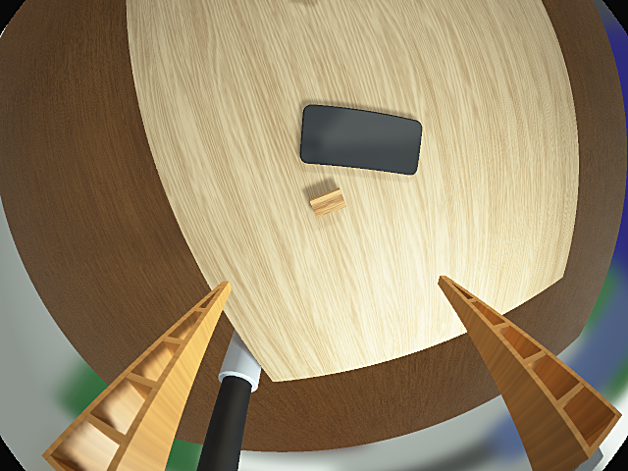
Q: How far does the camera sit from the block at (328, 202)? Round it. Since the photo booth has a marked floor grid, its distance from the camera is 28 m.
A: That 28 m doesn't fit this picture. I'd estimate 28 cm.
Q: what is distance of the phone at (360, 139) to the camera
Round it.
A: 25 cm.
